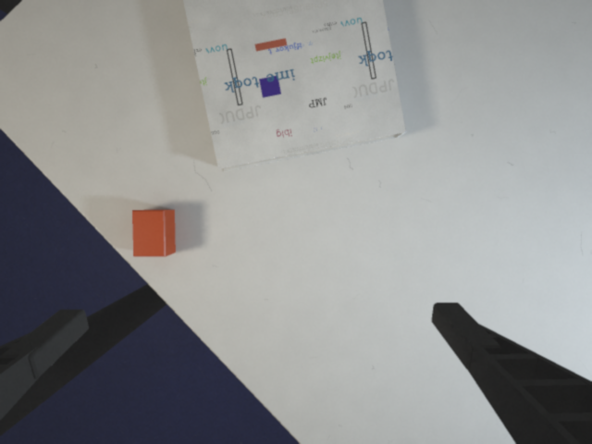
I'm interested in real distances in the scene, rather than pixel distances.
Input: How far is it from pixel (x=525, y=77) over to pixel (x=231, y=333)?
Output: approx. 357 millimetres
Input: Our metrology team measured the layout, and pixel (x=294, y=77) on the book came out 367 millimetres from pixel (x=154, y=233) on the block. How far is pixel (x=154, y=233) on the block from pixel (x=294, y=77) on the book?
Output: 367 millimetres
